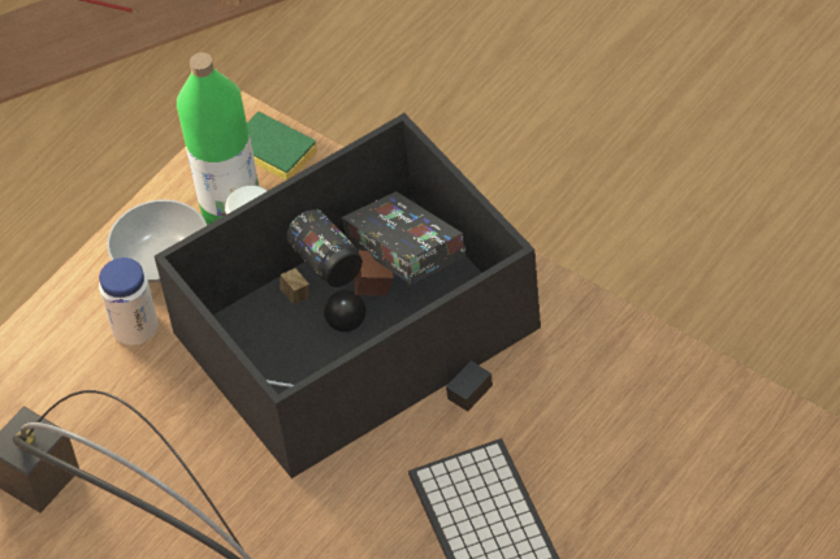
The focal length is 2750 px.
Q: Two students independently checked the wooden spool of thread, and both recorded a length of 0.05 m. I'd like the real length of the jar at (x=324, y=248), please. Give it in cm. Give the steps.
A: Distance ~ 365.6 cm
Edge pixels: (295, 217), (353, 279)
Apparent size = sqrt((353 - 295)**2 + (279 - 217)**2) = 85 px
Actual size = distance * apparent size / focal length = 365.6 * 85 / 2750 = 11.3 cm
